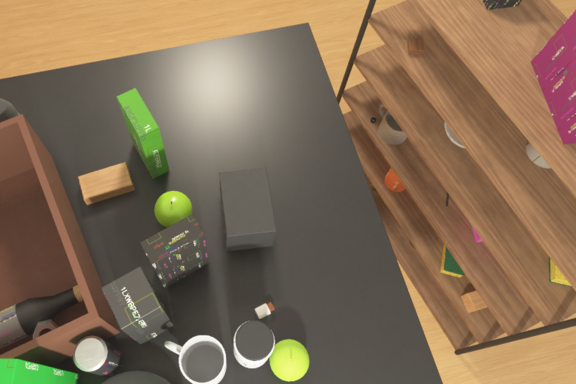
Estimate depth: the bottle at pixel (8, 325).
around 89.3 cm

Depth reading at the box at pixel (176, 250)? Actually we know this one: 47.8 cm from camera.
47.8 cm

